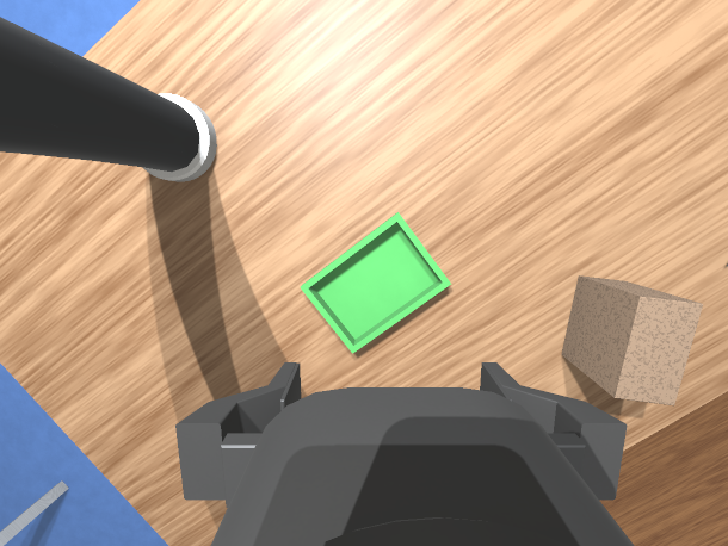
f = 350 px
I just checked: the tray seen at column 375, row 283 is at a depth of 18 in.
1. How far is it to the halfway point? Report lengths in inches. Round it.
That comes to 9 in.
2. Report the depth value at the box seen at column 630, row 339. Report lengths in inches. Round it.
The camera is 14 in from the box seen at column 630, row 339.
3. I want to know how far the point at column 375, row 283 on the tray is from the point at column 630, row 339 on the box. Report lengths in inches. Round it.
I get 11 in.
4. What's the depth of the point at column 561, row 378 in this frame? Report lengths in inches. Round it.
18 in from the camera.
